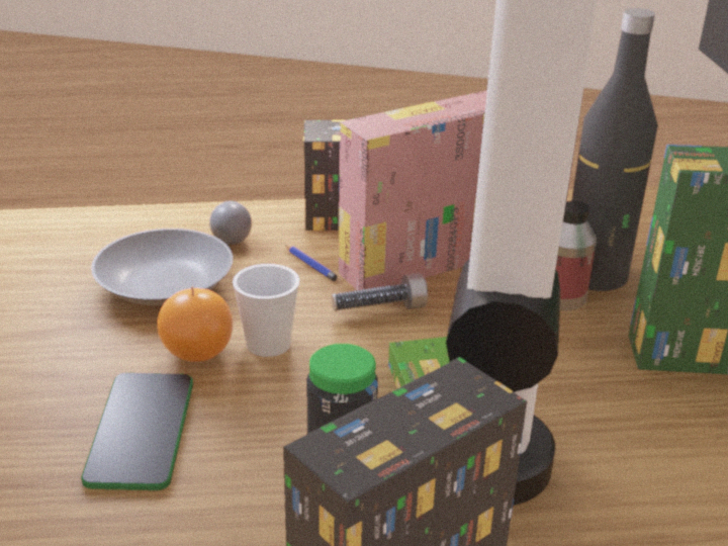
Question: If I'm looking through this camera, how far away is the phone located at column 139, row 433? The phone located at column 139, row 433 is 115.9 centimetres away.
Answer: 115.9 centimetres

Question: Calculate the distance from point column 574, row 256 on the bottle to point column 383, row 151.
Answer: roughly 29.7 centimetres

